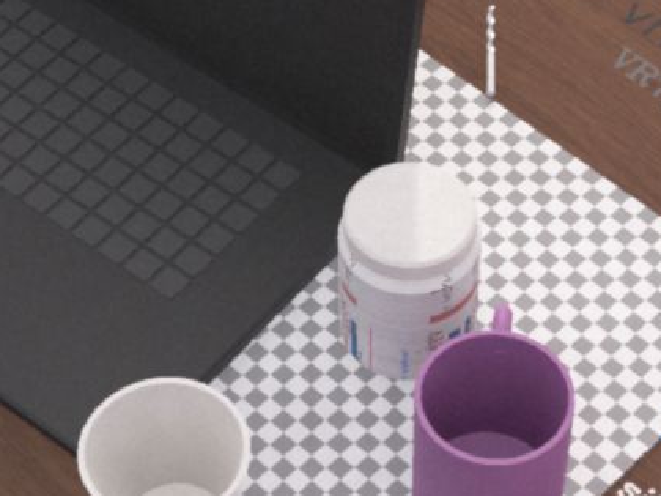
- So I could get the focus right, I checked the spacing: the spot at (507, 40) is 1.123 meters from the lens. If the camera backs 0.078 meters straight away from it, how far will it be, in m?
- 1.201 meters
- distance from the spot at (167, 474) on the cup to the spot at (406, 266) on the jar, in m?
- 0.144 meters
